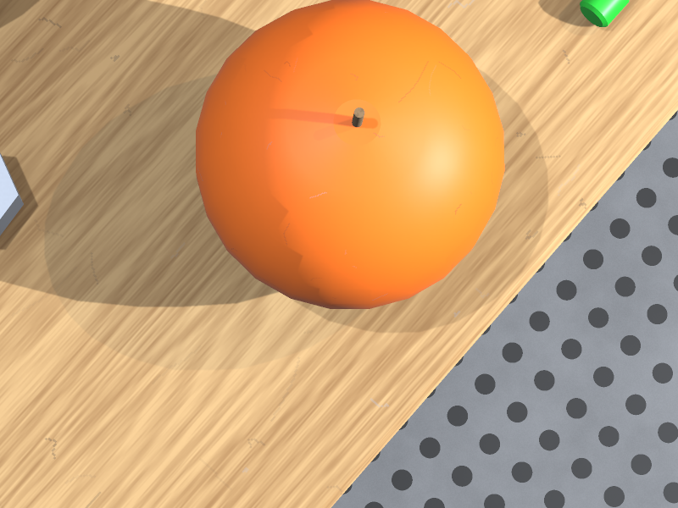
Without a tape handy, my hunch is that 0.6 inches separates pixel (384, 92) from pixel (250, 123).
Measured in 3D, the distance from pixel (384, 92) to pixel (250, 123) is 1.3 inches.
